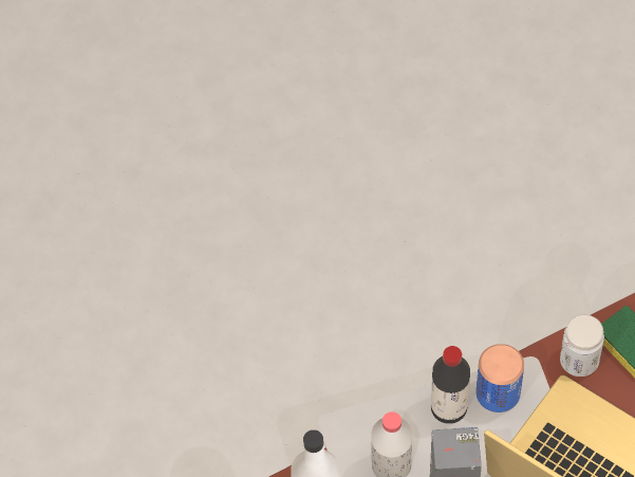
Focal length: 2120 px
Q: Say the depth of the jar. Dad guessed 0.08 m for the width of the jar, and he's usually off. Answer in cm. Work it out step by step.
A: Physical size ≈ 6.5 cm
Edge pixels: (562, 341), (601, 349)
Size in the image = √((601 − 562)² + (349 − 341)²) = 40 px
Distance = focal length × physical size / size in the image = 2120 × 6.5 / 40 = 344.5 cm
